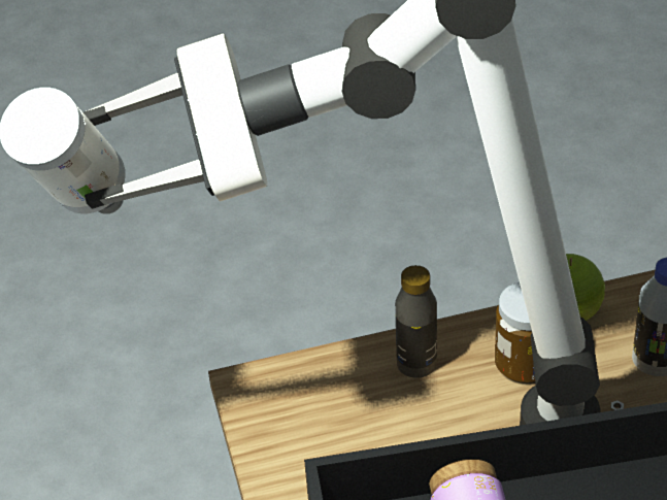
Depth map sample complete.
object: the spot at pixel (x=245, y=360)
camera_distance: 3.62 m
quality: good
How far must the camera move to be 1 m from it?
2.62 m
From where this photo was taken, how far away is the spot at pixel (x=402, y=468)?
about 2.06 m
